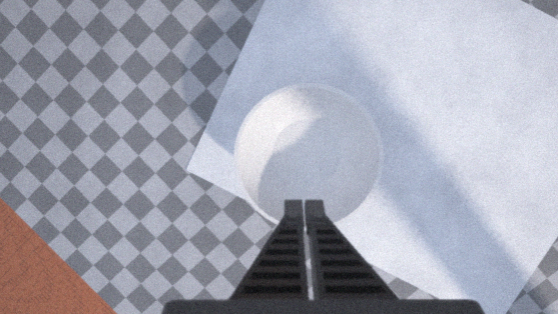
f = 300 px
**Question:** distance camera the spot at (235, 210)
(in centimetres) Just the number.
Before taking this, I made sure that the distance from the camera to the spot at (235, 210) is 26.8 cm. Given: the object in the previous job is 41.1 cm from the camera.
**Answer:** 26.8

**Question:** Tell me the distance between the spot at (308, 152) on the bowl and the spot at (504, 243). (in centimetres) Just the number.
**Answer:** 18.8

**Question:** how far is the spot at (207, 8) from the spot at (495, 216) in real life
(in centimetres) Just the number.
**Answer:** 30.1

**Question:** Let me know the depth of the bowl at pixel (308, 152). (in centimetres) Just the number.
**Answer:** 25.2

